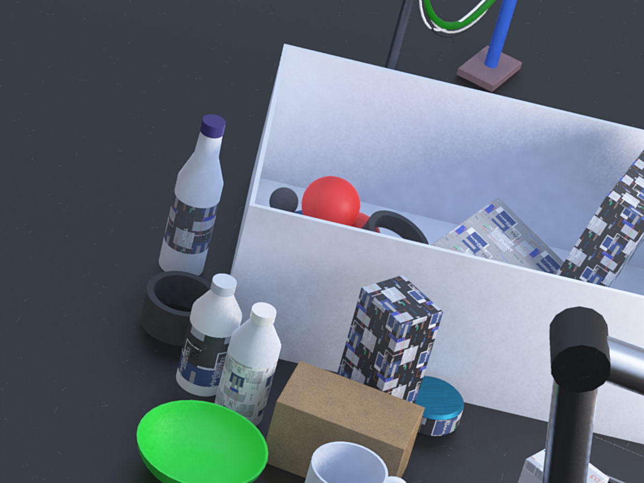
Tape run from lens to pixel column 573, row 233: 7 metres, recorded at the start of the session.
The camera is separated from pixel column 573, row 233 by 7 metres.
